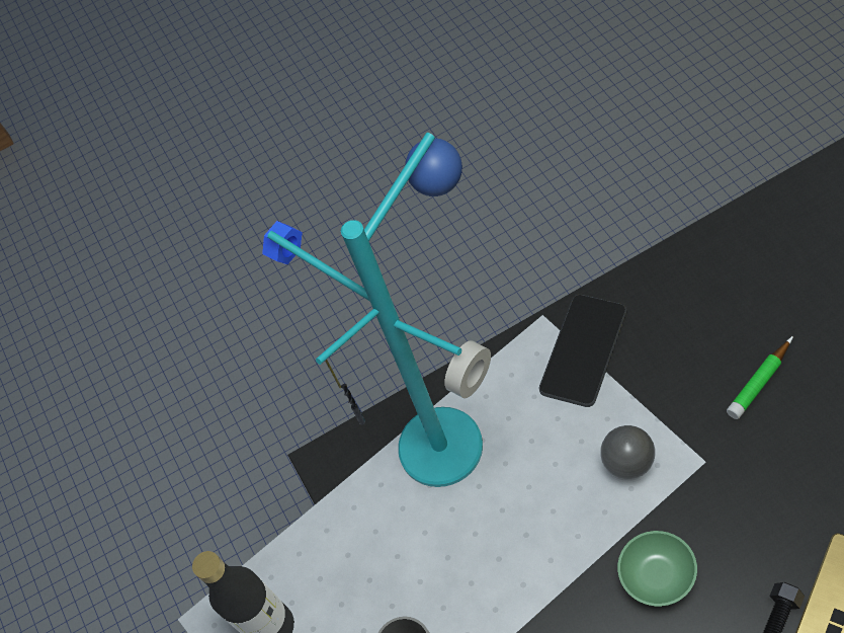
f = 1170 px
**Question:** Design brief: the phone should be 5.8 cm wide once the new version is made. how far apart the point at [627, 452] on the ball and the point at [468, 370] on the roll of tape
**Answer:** 30.1 cm

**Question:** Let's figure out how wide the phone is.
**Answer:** 7.4 cm

